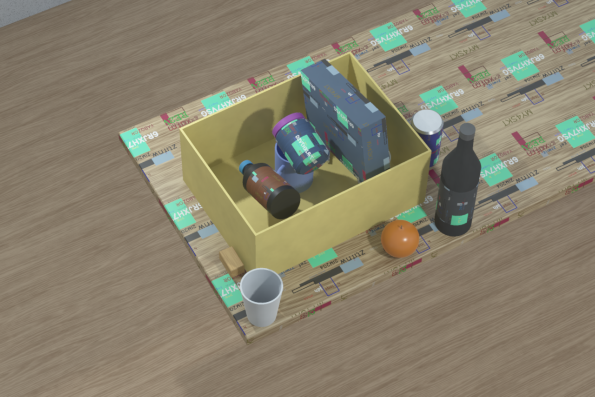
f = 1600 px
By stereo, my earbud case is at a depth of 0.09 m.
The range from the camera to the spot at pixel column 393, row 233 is 3.16 m.
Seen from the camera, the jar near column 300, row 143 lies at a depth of 3.14 m.
